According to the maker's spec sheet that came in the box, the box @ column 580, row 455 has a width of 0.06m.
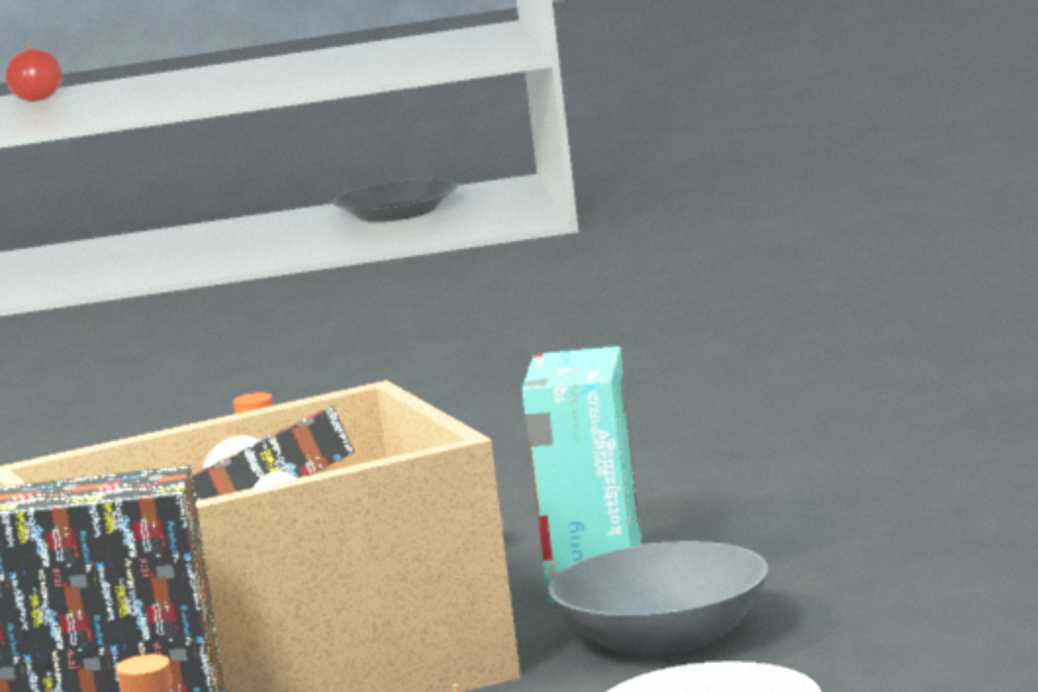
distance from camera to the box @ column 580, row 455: 1.84m
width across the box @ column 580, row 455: 0.06m
